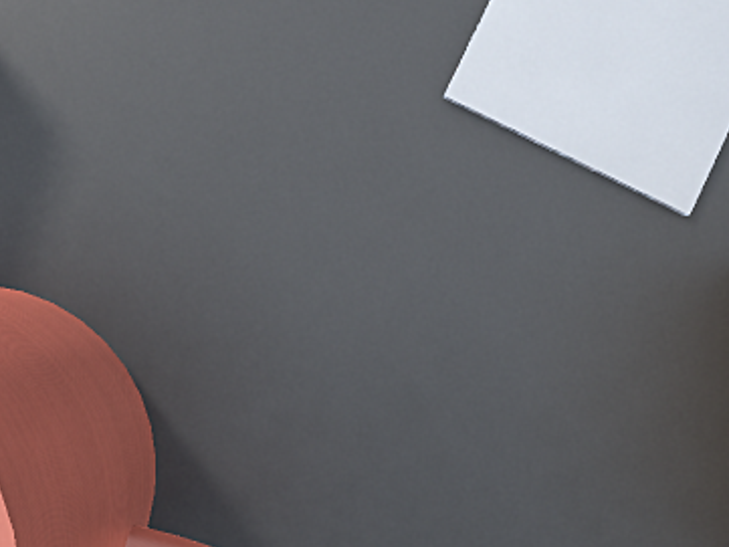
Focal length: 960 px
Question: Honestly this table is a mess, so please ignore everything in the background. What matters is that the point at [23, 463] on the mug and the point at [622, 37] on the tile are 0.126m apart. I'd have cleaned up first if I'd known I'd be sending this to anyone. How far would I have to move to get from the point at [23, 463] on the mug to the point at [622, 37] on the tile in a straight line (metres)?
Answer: 0.126 m

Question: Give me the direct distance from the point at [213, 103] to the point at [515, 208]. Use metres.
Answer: about 0.057 m

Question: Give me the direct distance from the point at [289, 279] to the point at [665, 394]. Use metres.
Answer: about 0.07 m

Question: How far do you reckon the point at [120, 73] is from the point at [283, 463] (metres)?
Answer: about 0.075 m

